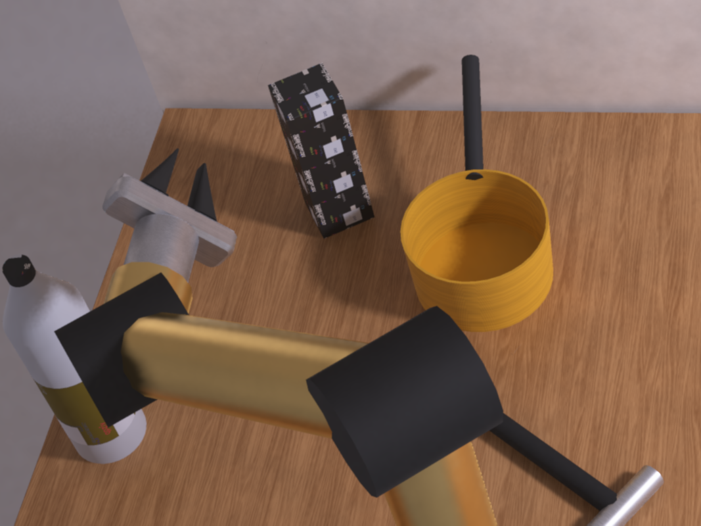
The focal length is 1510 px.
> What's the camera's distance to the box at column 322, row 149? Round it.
Approximately 1.78 metres.
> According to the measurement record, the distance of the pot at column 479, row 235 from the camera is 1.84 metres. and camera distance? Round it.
1.84 metres.
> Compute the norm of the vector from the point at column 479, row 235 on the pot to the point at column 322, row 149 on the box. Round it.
Approximately 0.22 metres.
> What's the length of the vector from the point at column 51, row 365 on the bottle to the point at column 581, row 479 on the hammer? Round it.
Approximately 0.57 metres.
